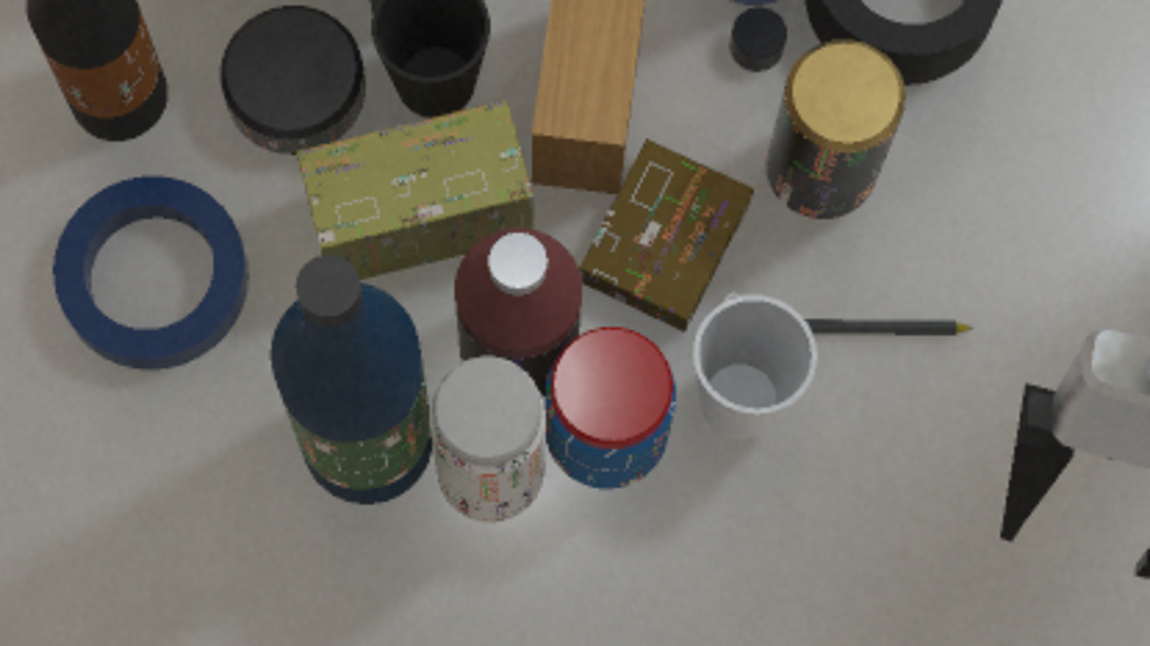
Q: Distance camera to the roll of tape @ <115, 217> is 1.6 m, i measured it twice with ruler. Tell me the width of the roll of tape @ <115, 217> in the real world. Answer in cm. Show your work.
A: Depth ≈ 160.0 cm (given)
Endpoints: (68, 315), (236, 230)
Span in pixels = √((236 − 68)² + (315 − 230)²) = 188 px
Focal length ≈ 2500 px
Real span = depth × span in pixels ÷ focal length = 160.0 × 188 ÷ 2500 = 12.0 cm
